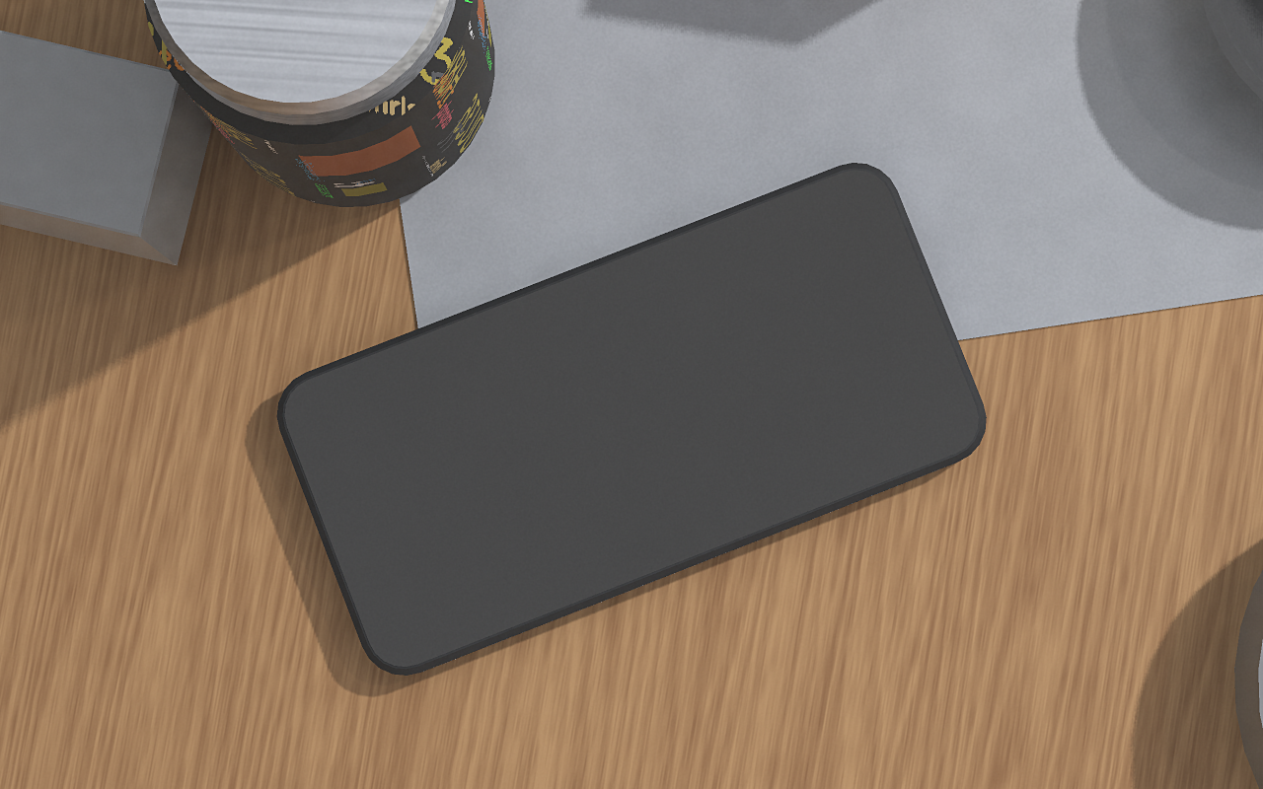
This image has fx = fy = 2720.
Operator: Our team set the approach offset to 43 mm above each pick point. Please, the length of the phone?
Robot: Around 152 mm long.
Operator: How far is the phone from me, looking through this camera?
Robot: About 621 mm from the camera.
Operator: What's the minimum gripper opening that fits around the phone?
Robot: Just about 73 mm.
